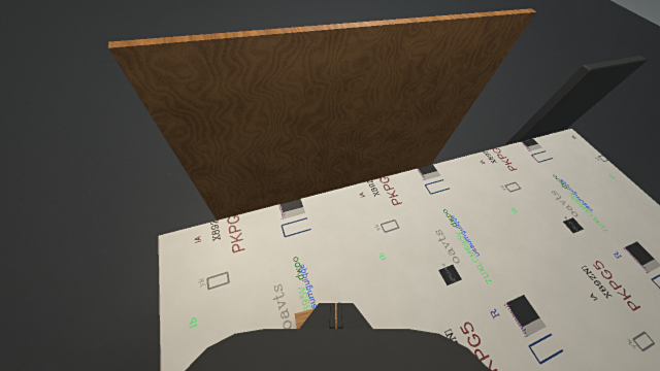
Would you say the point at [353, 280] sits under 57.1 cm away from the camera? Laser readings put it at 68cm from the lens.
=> No
